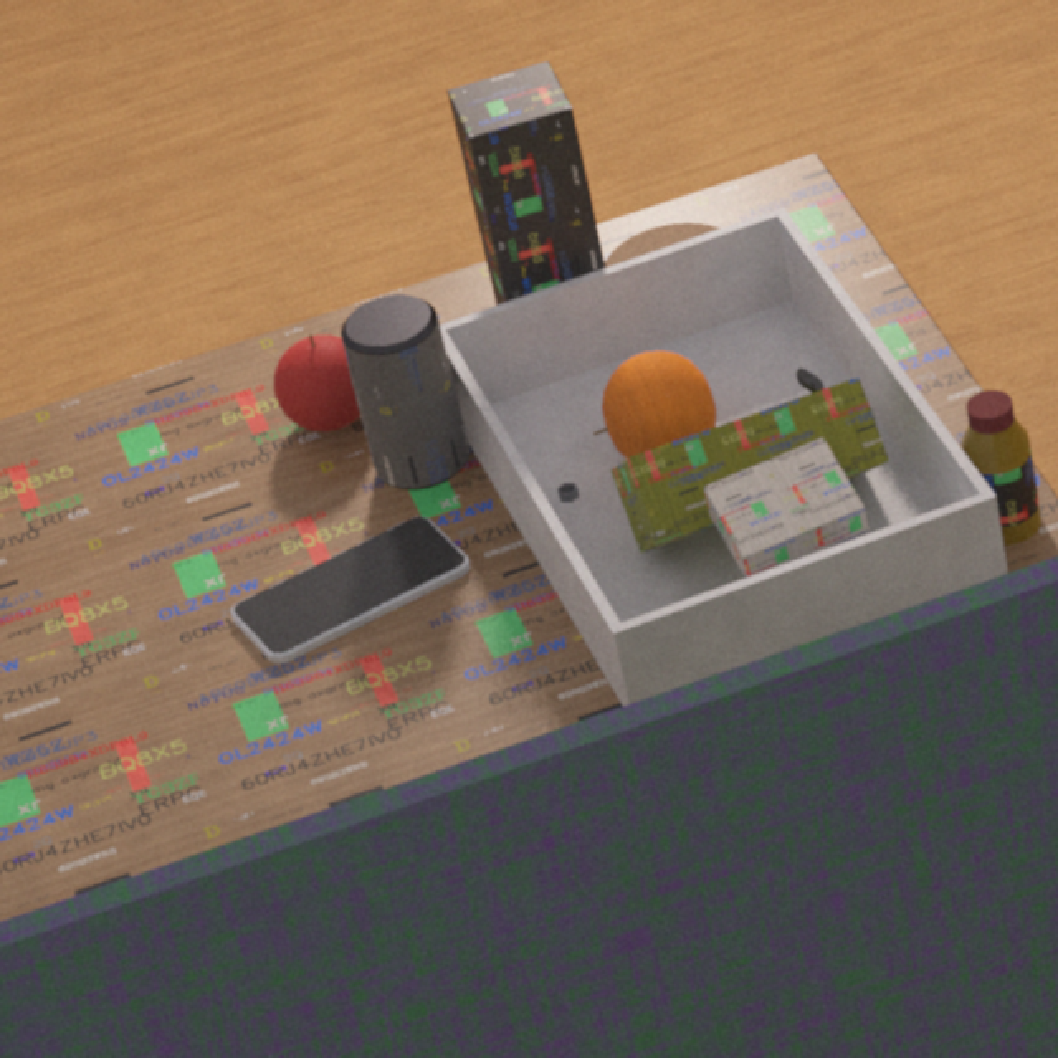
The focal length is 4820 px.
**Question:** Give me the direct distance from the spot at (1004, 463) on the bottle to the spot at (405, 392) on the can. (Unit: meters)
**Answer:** About 0.42 meters.

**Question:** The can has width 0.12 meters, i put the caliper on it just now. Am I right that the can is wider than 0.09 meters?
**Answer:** Yes.

